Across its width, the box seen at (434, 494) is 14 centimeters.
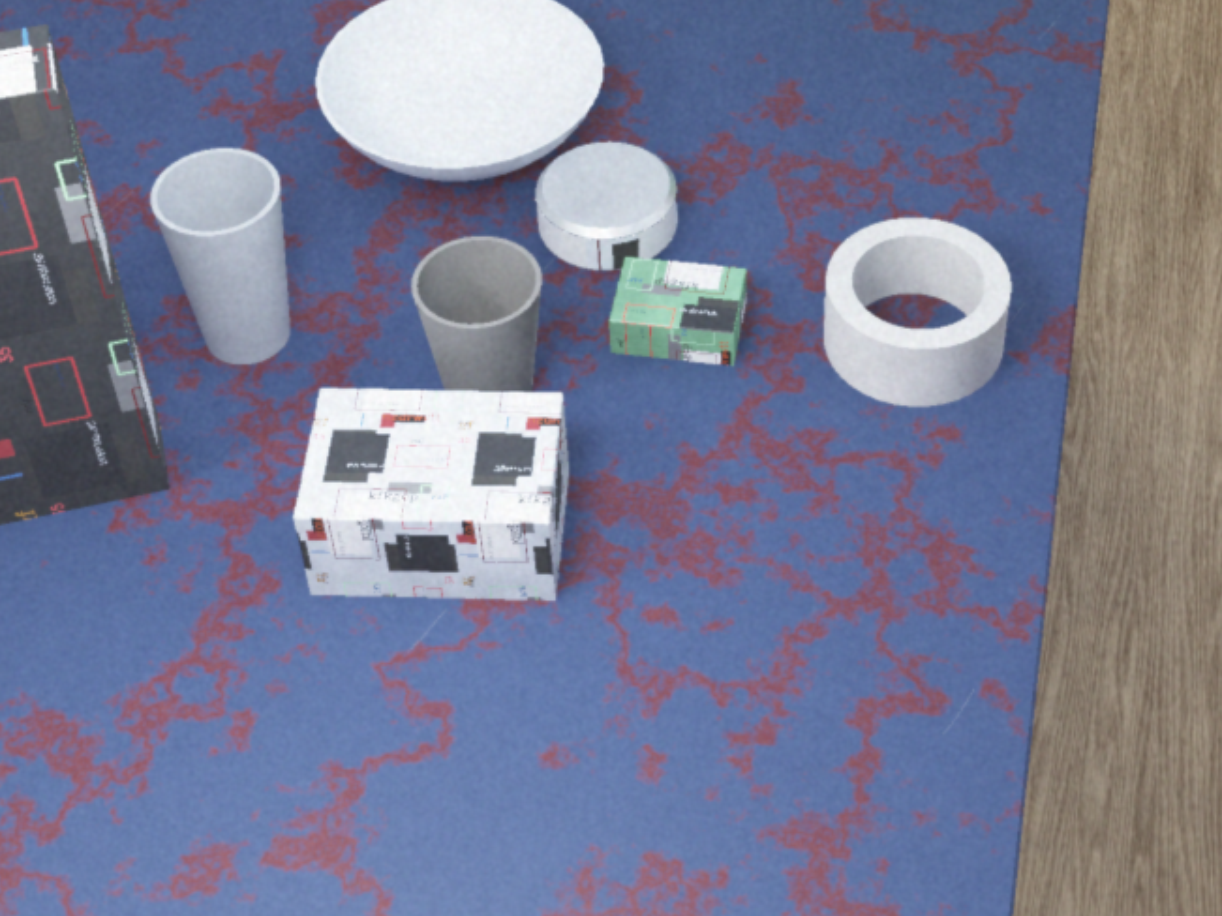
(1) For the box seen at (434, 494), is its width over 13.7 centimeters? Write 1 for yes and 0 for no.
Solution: 1
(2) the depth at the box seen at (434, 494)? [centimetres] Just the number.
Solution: 117.8
